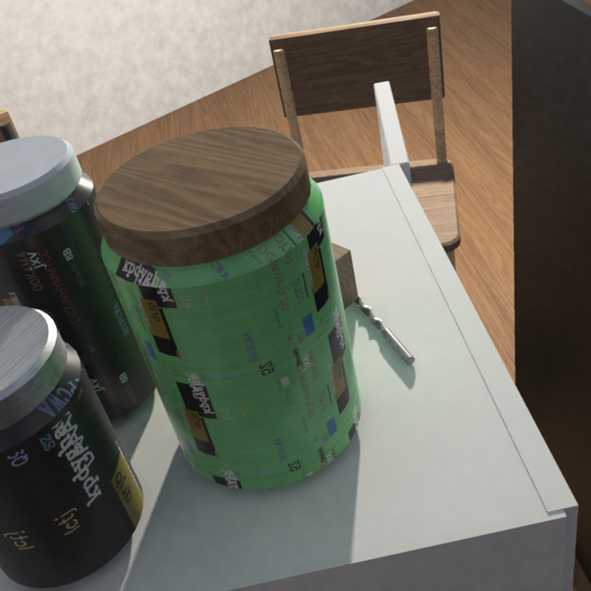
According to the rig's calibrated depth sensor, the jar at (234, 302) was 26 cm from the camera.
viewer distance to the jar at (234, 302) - 26 cm
